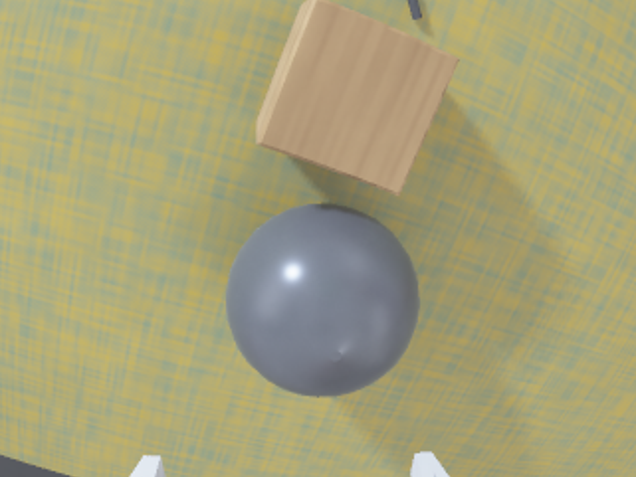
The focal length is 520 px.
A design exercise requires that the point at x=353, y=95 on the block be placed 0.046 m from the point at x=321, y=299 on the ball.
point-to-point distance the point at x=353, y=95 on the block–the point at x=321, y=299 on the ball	0.063 m
